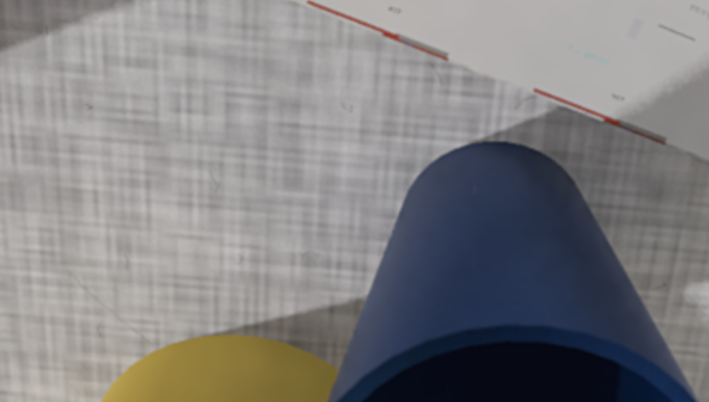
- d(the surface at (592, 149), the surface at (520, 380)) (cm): 6.2
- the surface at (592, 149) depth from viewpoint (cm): 25.2
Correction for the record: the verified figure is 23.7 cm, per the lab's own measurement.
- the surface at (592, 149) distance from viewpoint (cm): 23.7
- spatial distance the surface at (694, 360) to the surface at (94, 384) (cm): 16.3
